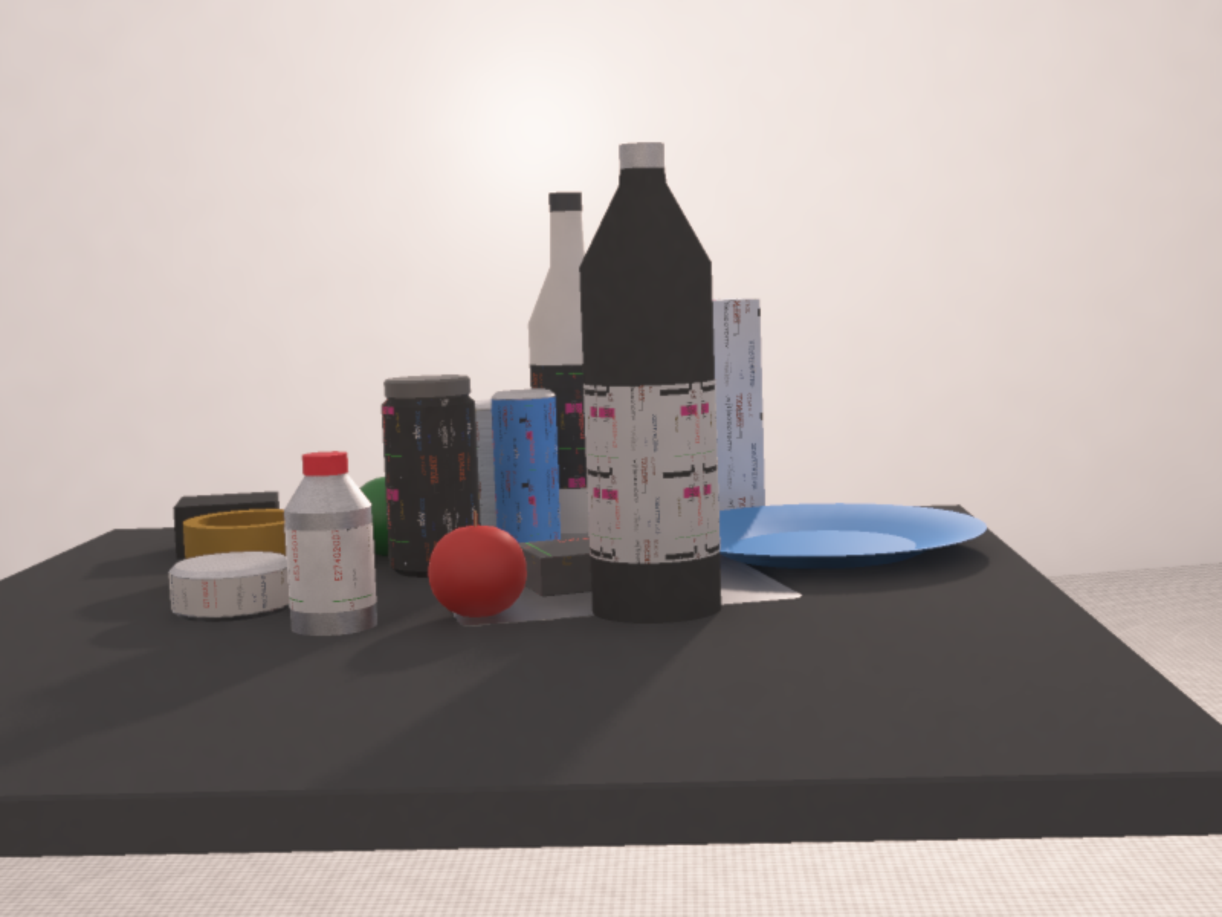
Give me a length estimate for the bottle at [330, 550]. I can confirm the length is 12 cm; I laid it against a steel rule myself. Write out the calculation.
True size ≈ 12.0 cm (as stated)
There's nothing to calculate: the length is 12.0 cm.
